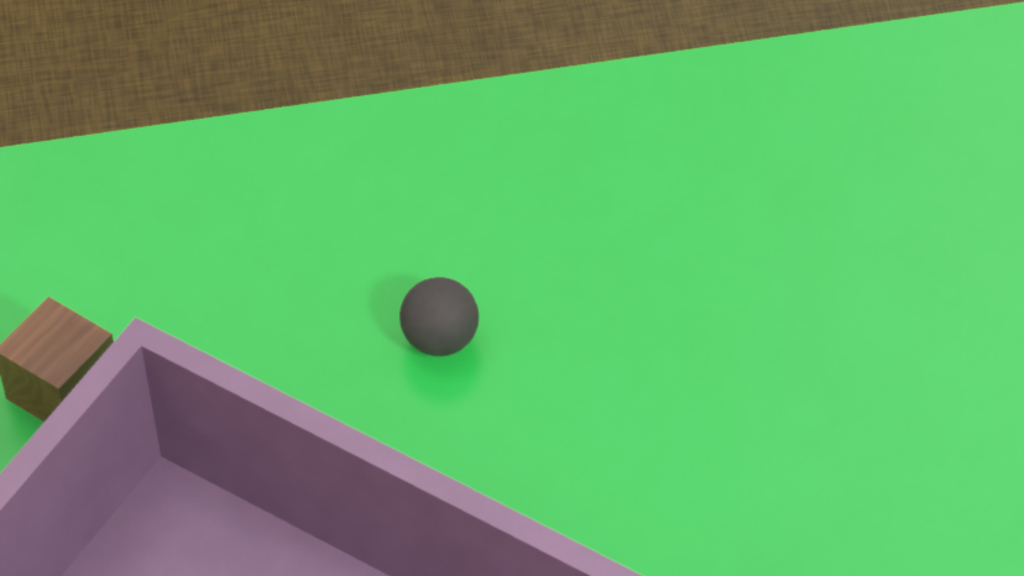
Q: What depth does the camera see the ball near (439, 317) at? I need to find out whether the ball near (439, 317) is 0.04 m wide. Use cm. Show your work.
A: Actual size ≈ 3.1 cm
Endpoints: (411, 288), (467, 344)
Size in pixels = sqrt((467 - 411)^2 + (344 - 288)^2) = 79 px
Focal length ≈ 3400 px
Distance = focal length * actual size / size in pixels = 3400 * 3.1 / 79 = 133.4 cm
